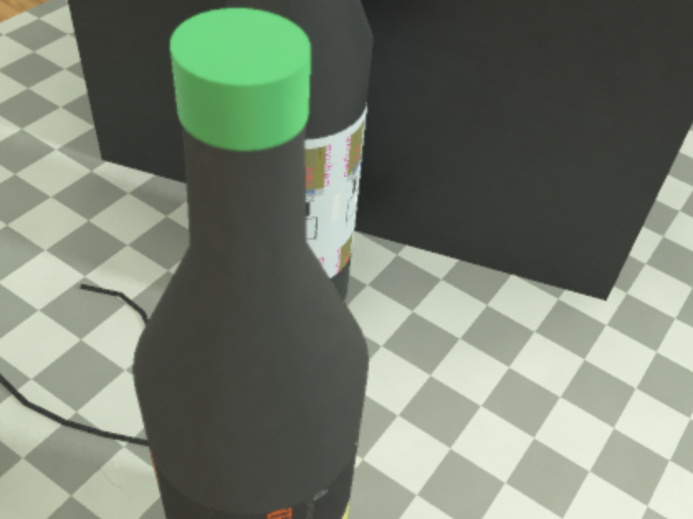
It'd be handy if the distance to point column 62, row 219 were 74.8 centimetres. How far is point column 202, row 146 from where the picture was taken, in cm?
18.3

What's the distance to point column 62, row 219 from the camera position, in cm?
55.8

